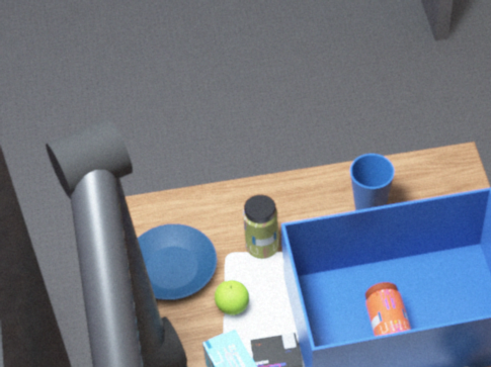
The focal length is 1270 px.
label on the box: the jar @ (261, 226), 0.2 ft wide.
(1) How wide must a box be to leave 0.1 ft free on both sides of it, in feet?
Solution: 0.4
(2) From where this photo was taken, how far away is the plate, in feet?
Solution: 7.8
